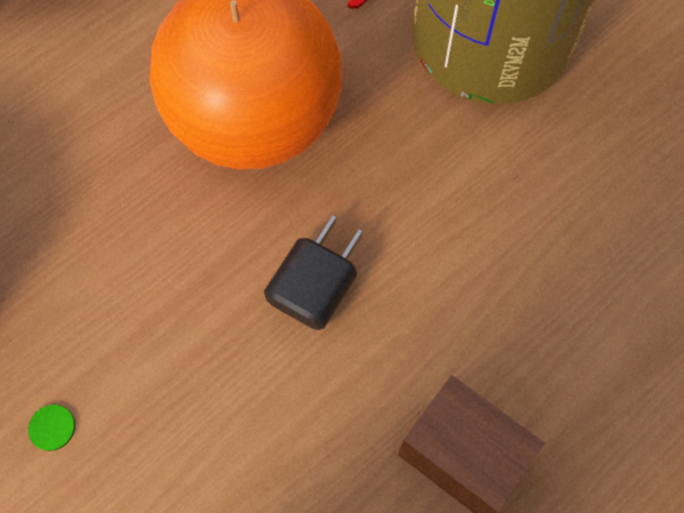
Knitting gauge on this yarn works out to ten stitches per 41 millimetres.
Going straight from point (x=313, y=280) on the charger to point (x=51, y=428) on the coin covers 119 millimetres.
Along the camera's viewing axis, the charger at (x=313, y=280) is 353 millimetres out.
